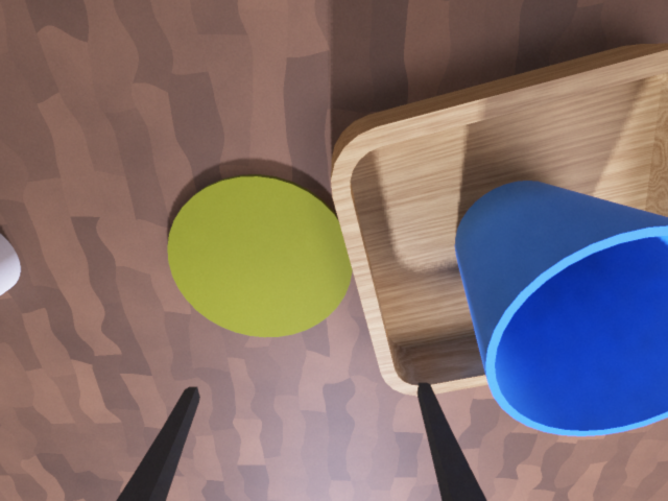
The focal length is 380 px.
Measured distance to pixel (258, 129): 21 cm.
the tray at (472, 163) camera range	21.5 cm
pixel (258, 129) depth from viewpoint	21 cm
